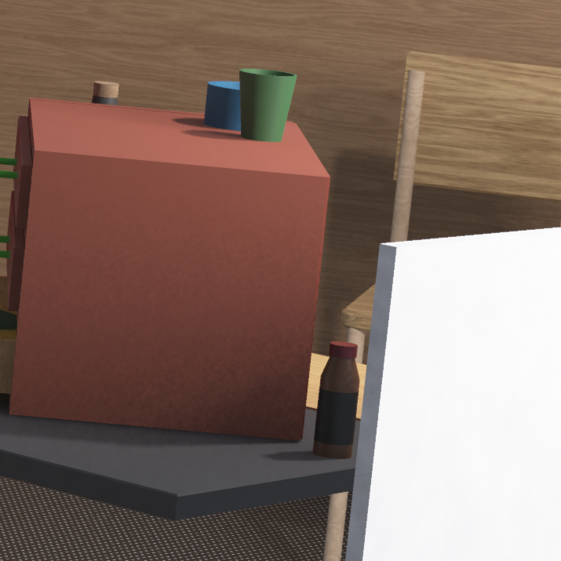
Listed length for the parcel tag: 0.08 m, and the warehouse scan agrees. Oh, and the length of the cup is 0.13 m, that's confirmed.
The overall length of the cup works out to 0.13 m.
